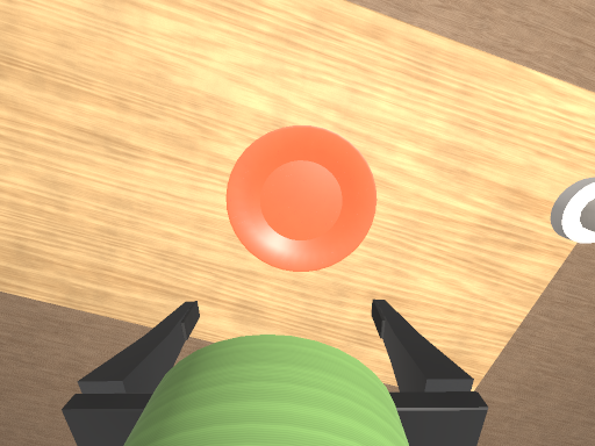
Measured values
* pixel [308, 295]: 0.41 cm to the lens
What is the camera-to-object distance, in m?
Roughly 0.409 m. The 0.41 cm figure must have the wrong number or unit.
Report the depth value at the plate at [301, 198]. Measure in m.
~0.355 m
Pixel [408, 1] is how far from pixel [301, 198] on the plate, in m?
~0.937 m
